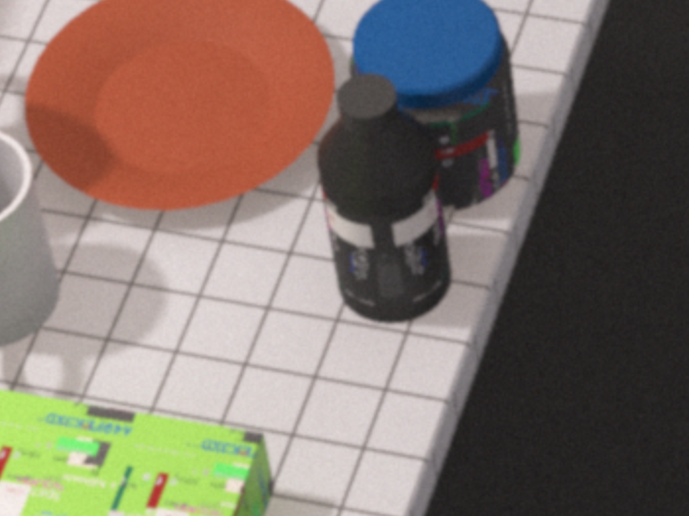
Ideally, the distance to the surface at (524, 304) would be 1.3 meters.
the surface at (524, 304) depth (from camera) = 2.84 meters.
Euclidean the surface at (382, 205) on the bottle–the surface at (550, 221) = 0.64 meters.
